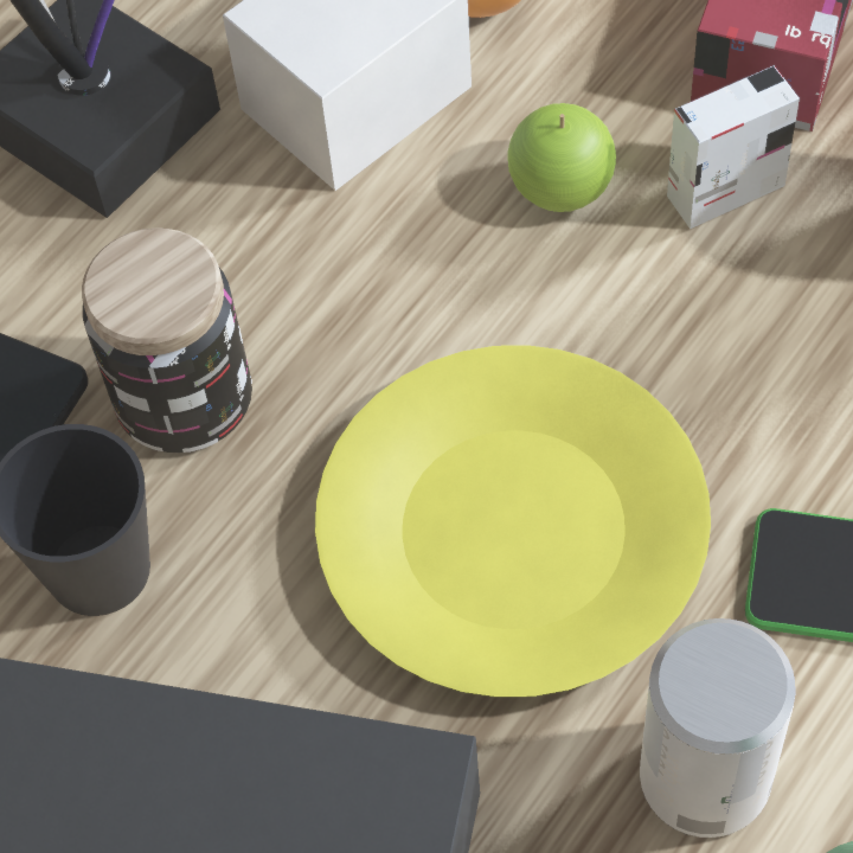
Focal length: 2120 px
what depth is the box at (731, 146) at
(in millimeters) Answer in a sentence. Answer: It's 1175 mm away.
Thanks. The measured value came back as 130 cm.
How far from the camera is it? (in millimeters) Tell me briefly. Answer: 1300 mm, going by the figure you gave.
